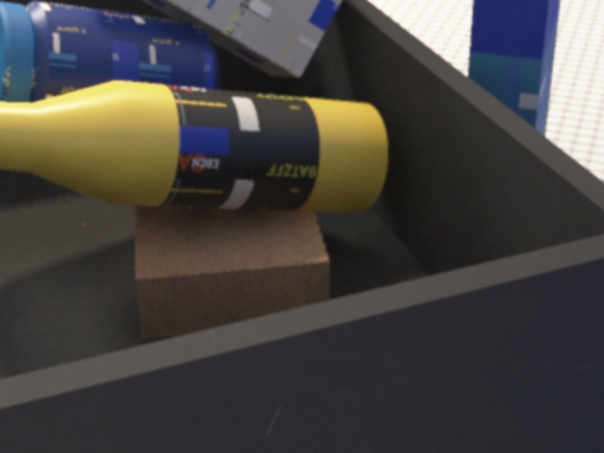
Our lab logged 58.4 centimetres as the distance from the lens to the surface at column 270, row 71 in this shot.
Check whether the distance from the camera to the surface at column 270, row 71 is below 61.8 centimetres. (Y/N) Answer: Y.
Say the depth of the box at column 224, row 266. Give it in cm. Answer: Approx. 49.3 centimetres.
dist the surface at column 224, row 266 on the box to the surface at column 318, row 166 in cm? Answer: Approx. 6.5 centimetres.
